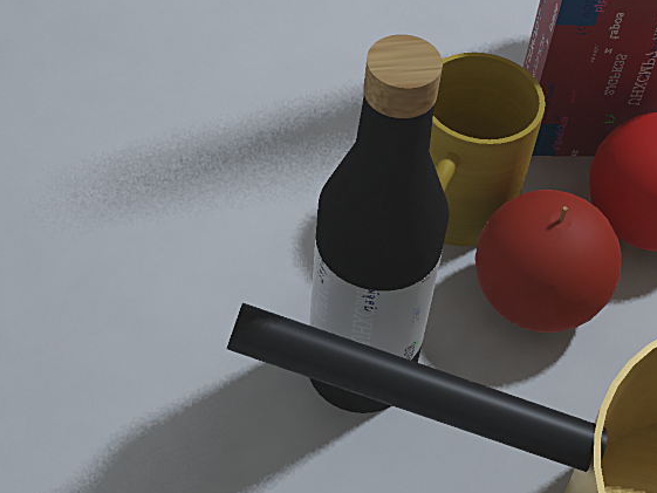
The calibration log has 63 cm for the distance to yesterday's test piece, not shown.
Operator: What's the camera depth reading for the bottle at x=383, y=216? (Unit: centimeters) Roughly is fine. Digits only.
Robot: 51
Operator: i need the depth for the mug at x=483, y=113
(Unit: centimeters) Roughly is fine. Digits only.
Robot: 70
